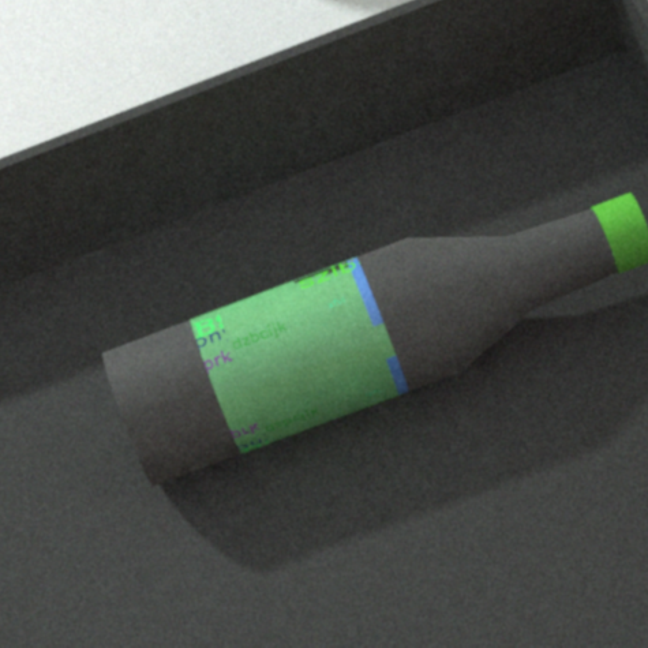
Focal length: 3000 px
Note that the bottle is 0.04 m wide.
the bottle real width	0.04 m.
